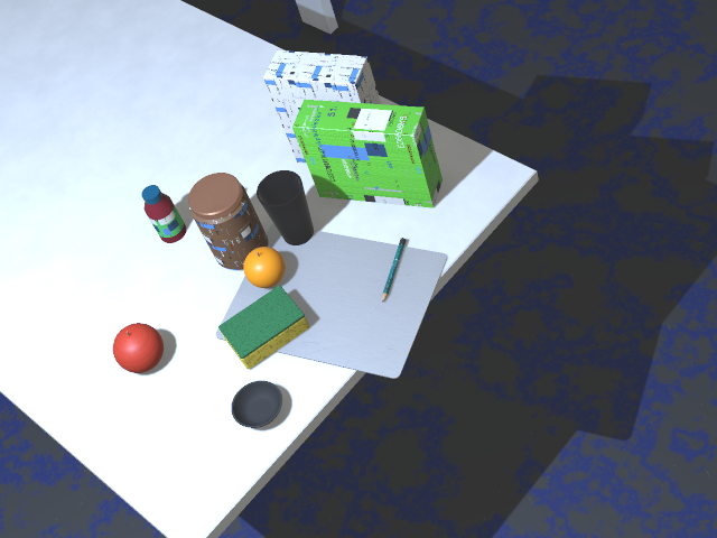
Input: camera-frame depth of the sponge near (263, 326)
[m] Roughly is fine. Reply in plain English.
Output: The depth of the sponge near (263, 326) is 1.7 m.
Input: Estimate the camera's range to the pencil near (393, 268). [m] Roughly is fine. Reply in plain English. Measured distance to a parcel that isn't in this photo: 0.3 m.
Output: In camera coordinates, the pencil near (393, 268) has a depth of 1.7 m.
